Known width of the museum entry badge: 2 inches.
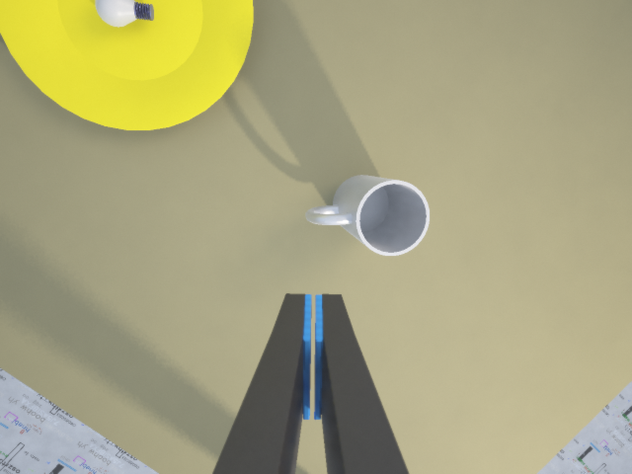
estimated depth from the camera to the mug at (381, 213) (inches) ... 17.6
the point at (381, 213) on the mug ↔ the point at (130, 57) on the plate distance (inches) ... 11.5
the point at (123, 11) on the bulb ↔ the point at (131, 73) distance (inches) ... 2.1
